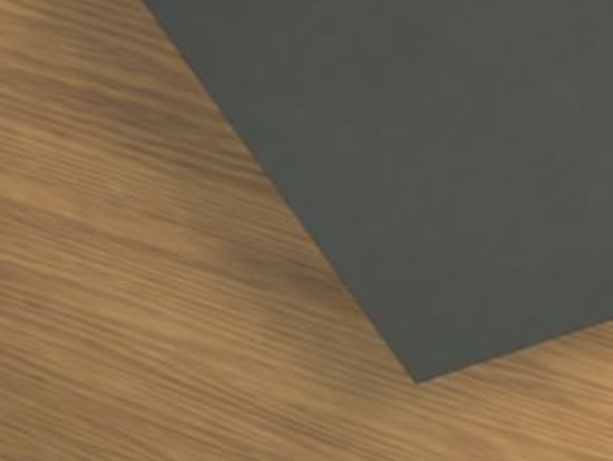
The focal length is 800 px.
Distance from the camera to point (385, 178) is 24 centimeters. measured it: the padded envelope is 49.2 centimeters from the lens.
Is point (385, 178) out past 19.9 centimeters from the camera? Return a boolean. true
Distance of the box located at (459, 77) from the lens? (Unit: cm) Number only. 21.6
